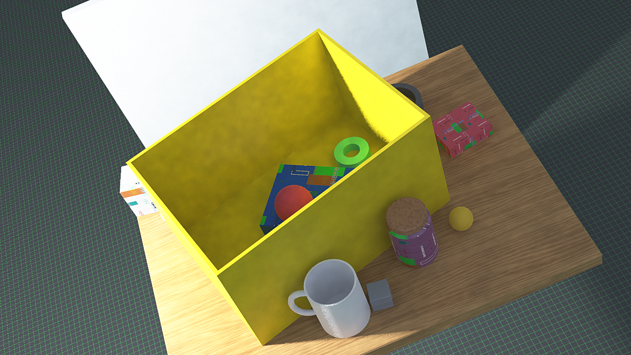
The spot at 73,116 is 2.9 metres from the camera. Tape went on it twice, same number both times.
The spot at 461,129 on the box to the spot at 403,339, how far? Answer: 0.35 metres.
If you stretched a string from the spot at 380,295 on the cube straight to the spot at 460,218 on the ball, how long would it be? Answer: 0.16 metres.
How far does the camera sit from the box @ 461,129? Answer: 1.37 metres.
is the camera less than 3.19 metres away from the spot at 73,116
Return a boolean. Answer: True
